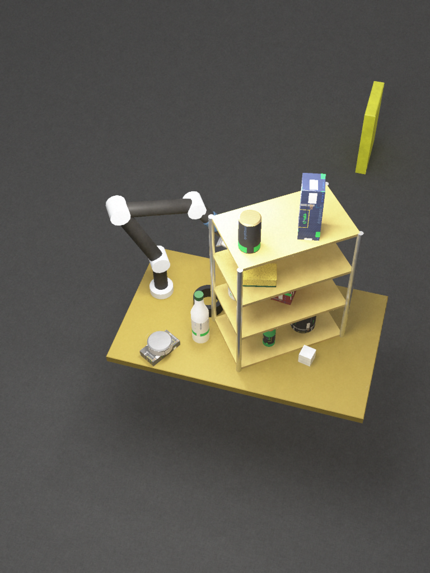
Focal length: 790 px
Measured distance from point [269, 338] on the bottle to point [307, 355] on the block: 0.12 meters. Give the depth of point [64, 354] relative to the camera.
That's 3.03 meters.
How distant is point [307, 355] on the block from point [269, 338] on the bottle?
Straight line: 0.12 meters.
